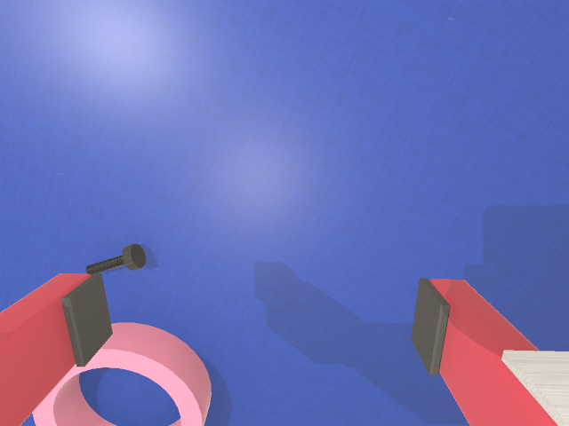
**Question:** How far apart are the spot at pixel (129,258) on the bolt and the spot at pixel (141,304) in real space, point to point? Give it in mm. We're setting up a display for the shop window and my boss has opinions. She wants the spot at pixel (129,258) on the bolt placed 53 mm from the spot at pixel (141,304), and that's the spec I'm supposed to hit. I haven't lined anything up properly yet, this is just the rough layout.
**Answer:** around 40 mm

